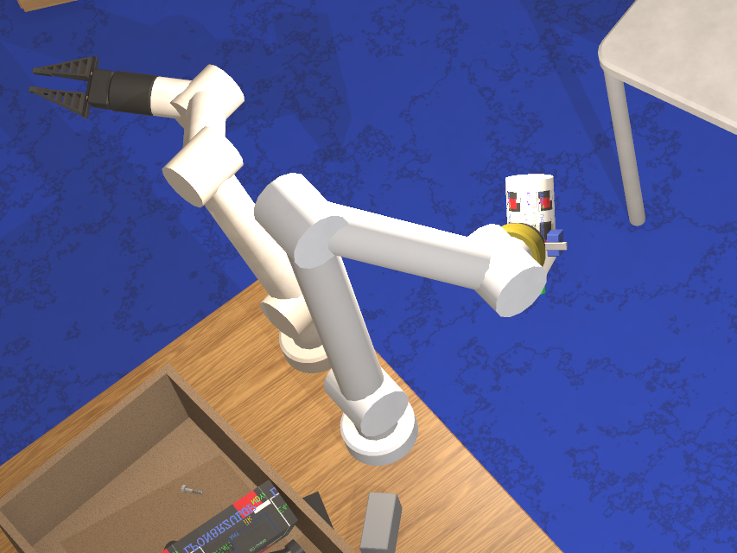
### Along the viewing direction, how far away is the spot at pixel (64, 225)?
4.16 m

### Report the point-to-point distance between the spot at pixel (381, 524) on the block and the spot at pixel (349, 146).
1.4 m

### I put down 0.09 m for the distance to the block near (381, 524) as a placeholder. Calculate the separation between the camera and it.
2.85 m

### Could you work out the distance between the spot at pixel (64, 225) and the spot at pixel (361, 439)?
1.38 m

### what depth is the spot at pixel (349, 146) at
4.13 m

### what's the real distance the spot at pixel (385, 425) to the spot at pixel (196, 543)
0.29 m

